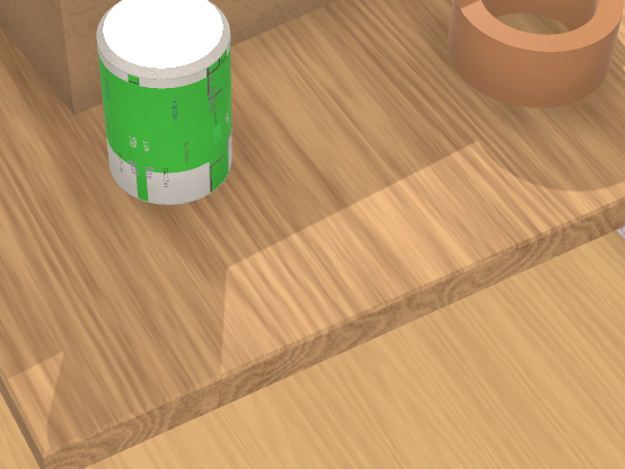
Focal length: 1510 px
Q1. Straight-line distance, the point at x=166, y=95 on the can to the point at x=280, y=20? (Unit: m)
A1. 0.198 m

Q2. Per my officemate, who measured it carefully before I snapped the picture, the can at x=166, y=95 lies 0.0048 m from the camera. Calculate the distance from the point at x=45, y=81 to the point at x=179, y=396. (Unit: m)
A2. 0.259 m

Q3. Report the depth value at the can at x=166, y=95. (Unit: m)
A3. That 0.0048 m doesn't fit this picture. I'd estimate 0.821 m.

